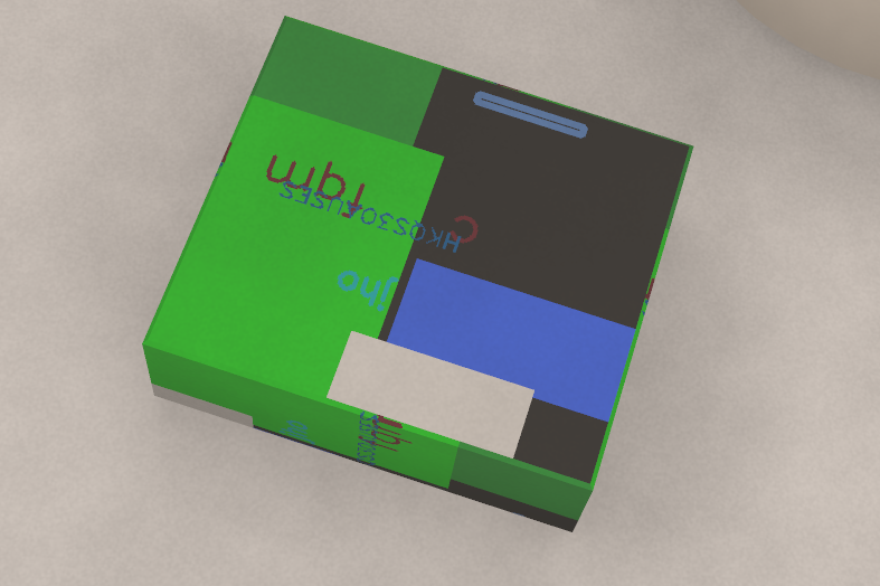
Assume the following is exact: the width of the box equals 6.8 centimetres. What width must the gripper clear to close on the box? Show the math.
True span ≈ 6.8 cm (from the question)
There's nothing to calculate: the width is 6.8 cm.
